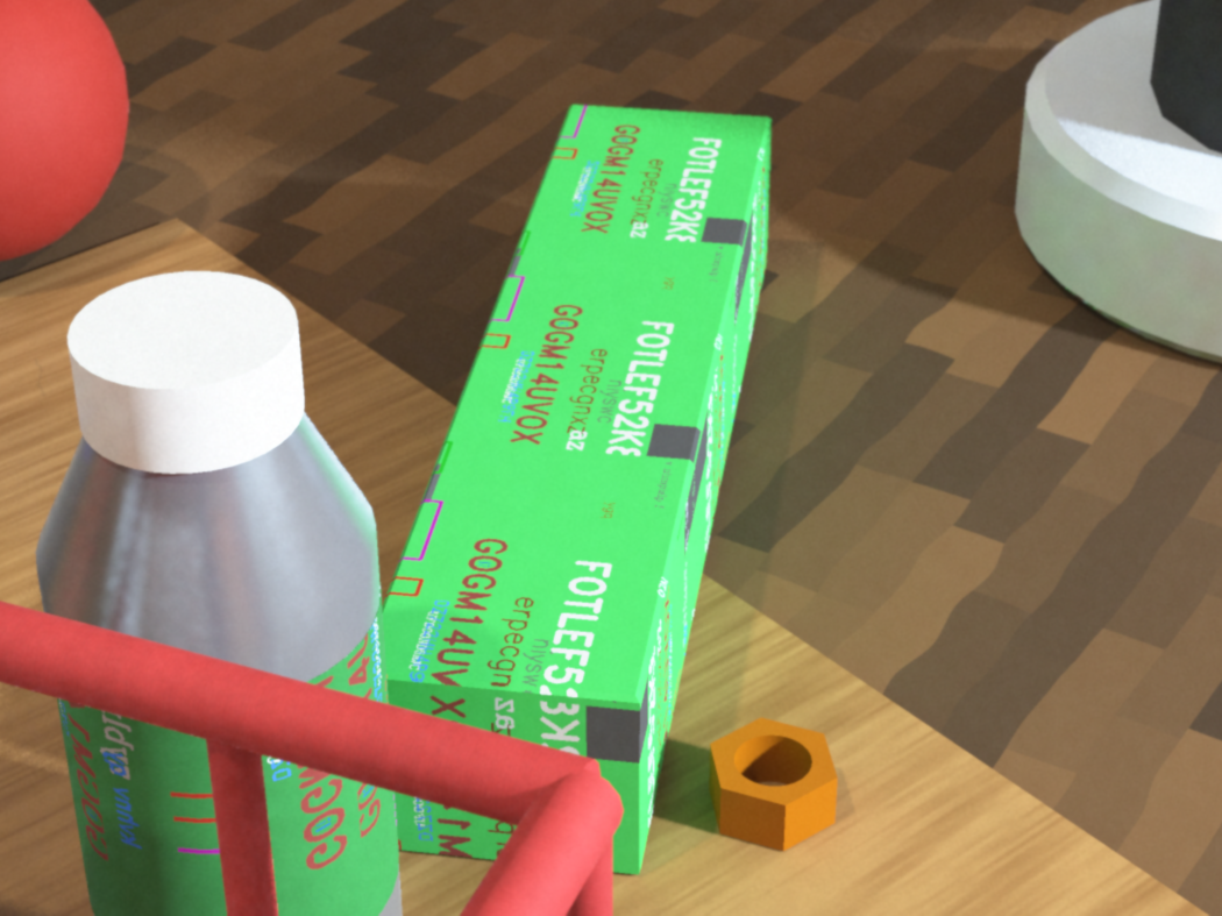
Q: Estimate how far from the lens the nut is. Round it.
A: approximately 0.41 m
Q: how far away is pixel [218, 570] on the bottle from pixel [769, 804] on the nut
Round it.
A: approximately 0.12 m
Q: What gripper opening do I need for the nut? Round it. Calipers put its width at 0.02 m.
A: 0.02 m
